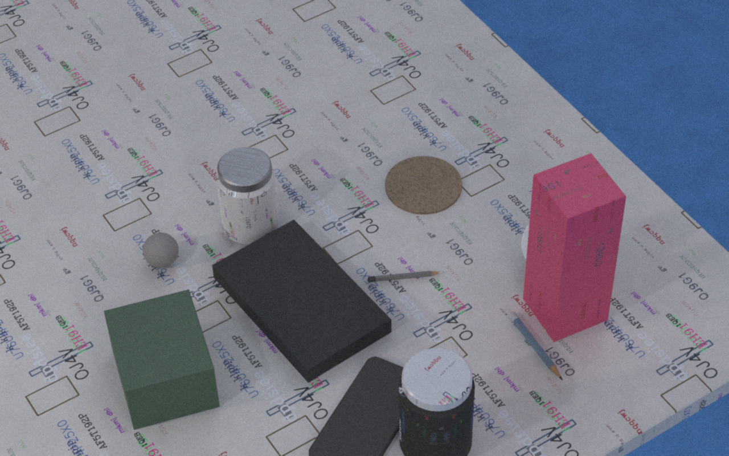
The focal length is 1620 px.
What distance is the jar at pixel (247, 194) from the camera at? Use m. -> 1.91 meters
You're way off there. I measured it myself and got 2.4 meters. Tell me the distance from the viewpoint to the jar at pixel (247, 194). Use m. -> 2.4 meters
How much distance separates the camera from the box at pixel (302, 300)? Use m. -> 2.37 meters
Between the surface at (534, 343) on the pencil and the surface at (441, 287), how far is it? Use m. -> 0.18 meters
